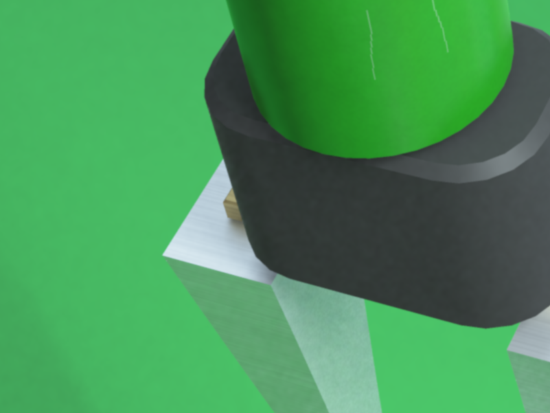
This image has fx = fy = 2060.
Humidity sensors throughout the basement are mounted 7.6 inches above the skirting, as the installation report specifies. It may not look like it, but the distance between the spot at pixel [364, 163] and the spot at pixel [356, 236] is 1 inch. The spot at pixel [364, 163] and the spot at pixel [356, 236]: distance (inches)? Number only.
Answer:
1
